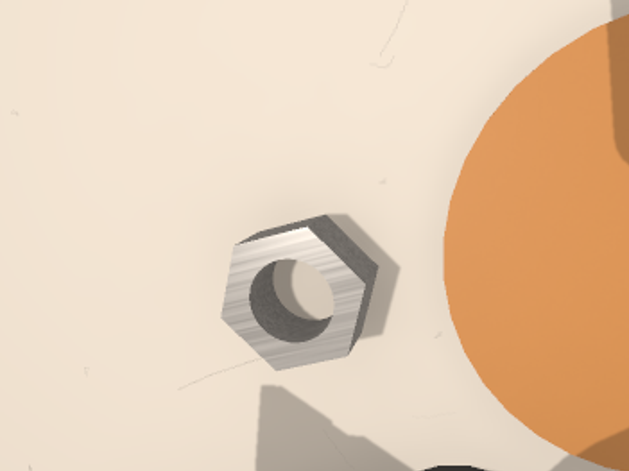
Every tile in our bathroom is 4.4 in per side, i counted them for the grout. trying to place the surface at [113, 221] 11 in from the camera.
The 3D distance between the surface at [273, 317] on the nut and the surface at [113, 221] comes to 1.6 in.
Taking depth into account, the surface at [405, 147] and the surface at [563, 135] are 1.1 in apart.
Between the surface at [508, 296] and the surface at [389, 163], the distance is 1.3 in.
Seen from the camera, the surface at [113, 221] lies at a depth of 5.8 in.
